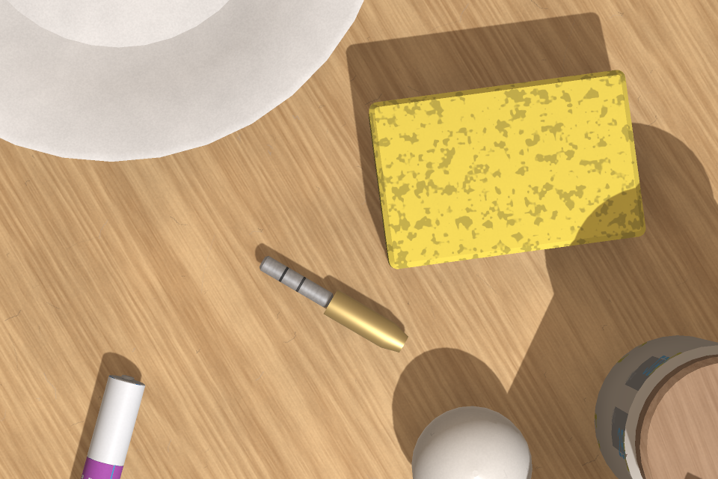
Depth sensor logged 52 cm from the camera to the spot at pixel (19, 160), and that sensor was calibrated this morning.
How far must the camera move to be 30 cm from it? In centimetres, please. Going by the figure you gave, it's 22 cm.
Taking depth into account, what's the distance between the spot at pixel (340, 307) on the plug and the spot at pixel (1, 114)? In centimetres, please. 10.5 cm
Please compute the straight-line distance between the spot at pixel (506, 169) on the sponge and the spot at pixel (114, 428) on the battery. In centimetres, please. Straight line: 12.7 cm.
